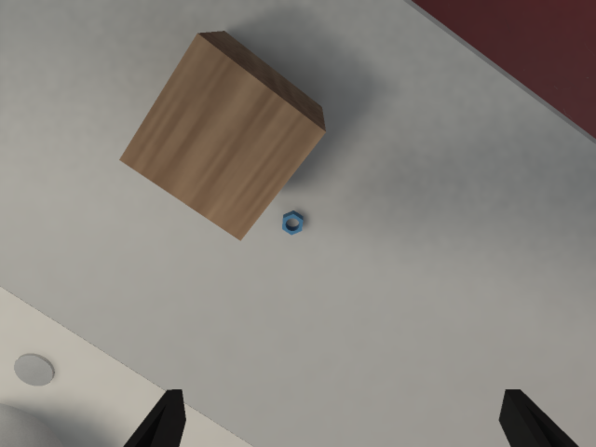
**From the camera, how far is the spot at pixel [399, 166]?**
21.5 cm

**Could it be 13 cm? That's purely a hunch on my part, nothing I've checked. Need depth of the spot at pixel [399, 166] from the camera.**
21.5 cm

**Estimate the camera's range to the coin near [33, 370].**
26.4 cm

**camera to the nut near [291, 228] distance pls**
22.6 cm

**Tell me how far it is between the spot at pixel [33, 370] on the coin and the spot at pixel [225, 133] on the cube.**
19.9 cm

